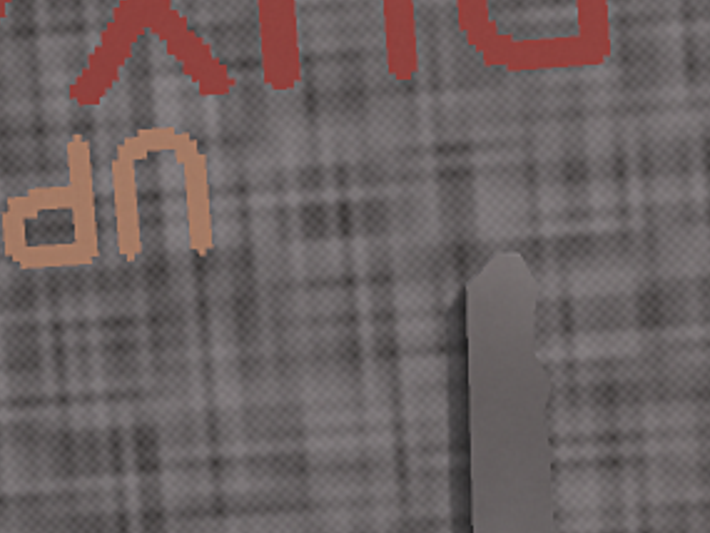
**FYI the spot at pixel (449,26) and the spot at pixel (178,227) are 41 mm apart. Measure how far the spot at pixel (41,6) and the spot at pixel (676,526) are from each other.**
100 mm

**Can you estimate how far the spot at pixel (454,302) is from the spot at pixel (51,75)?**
56 mm

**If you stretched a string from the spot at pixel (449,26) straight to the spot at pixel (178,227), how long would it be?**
41 mm

